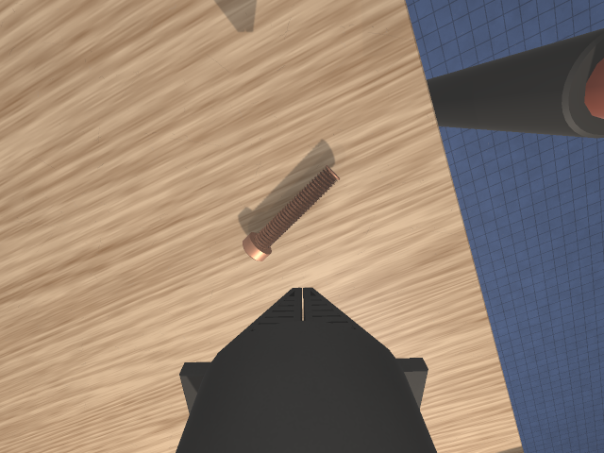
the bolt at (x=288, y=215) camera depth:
10.7 in
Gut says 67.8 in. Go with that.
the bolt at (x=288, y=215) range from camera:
10.7 in
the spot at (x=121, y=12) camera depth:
9 in
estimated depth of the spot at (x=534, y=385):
58.7 in
